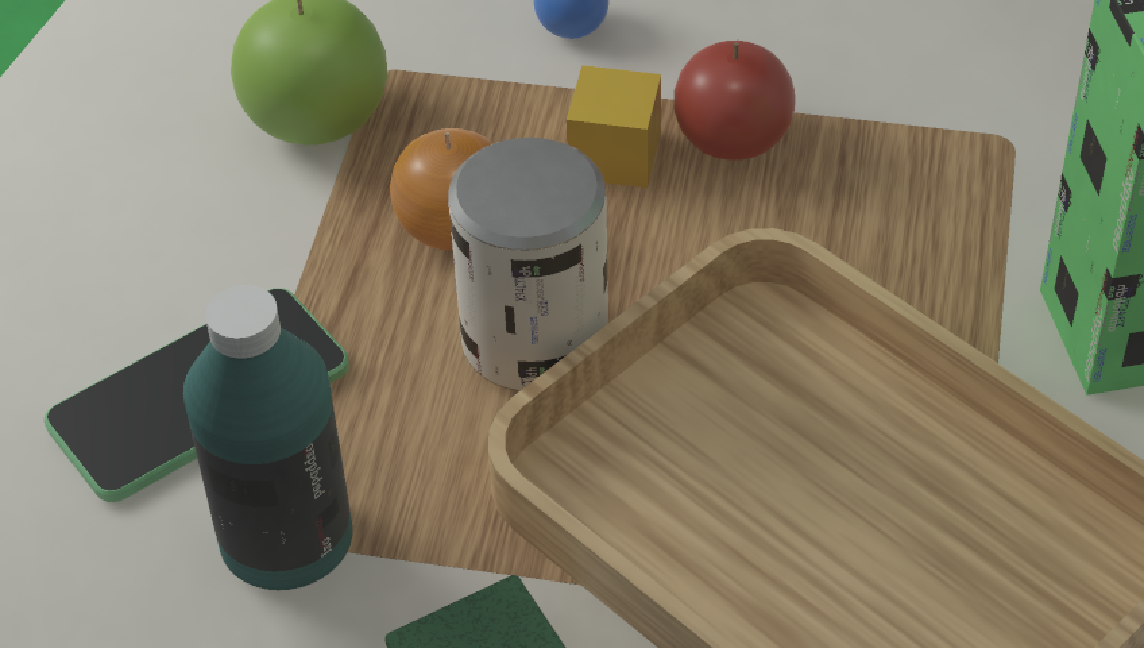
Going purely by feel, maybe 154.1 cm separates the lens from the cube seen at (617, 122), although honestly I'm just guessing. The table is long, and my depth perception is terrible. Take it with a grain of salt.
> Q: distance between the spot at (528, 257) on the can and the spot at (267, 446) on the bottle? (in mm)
157 millimeters
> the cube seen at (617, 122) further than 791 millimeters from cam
Yep
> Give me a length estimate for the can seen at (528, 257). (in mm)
115 millimeters
